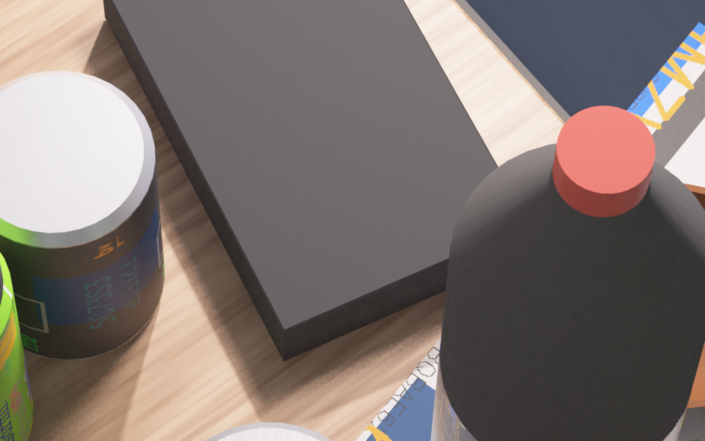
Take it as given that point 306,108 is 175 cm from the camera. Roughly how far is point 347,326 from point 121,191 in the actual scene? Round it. 18 cm
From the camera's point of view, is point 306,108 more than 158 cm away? Yes
